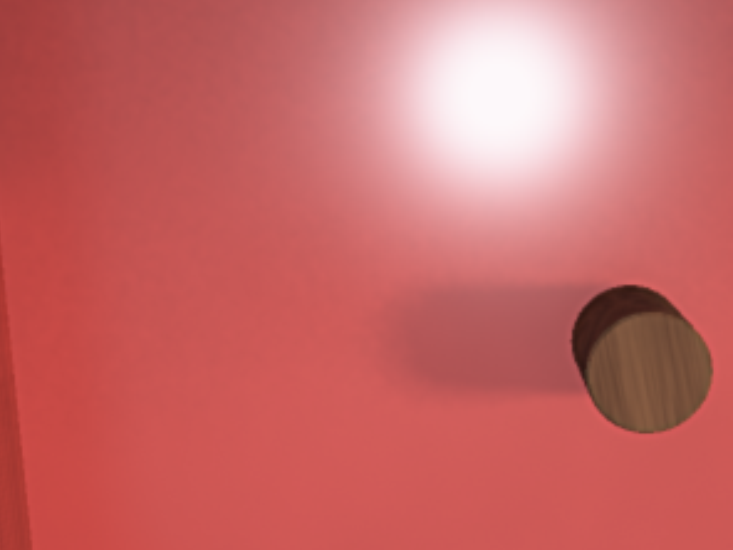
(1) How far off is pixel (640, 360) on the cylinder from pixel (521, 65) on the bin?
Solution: about 2.3 inches
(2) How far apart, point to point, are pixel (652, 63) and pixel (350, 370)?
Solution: about 3.2 inches
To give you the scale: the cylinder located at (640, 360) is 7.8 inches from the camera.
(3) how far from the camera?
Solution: 7.8 inches
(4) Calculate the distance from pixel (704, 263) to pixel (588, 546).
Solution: about 2.4 inches
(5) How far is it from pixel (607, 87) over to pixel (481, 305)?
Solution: about 1.9 inches
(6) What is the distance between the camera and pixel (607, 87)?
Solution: about 8.4 inches
